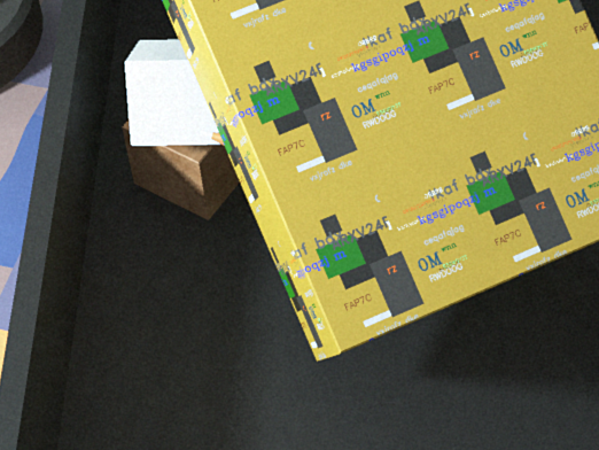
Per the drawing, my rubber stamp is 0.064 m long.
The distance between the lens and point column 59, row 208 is 0.889 m.
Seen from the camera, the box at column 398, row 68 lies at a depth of 0.821 m.
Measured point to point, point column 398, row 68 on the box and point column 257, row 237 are 0.159 m apart.
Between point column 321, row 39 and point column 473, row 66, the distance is 0.065 m.
